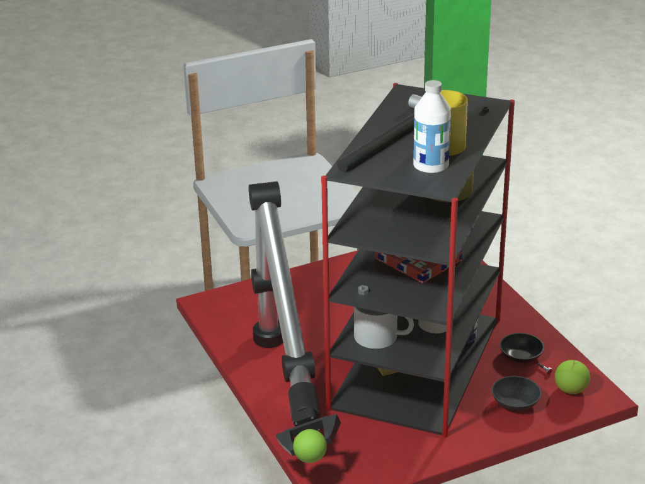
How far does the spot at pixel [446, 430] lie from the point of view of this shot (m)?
approximately 2.65 m

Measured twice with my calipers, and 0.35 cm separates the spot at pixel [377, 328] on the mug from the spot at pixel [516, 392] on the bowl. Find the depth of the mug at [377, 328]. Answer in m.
approximately 2.65 m

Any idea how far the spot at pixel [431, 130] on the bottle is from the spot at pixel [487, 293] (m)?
approximately 0.56 m

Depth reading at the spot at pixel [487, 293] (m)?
approximately 2.84 m

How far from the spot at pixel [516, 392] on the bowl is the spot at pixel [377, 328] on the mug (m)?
I think there's been a mix-up: it looks like 0.35 m, not 0.35 cm.

